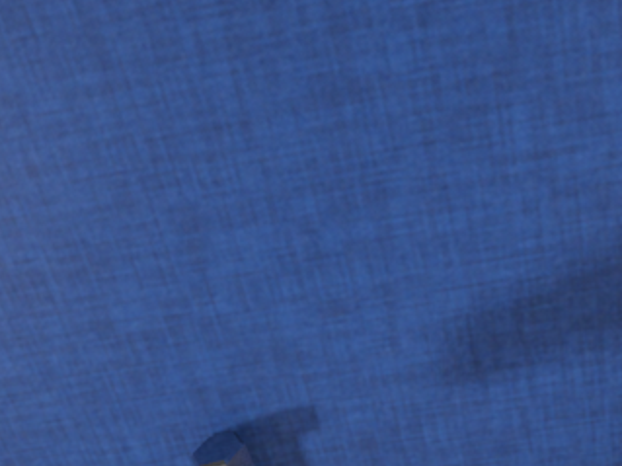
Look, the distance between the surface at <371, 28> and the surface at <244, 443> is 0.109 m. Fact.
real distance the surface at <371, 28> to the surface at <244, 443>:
0.109 m
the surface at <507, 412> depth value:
0.185 m
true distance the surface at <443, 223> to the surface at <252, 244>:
0.044 m
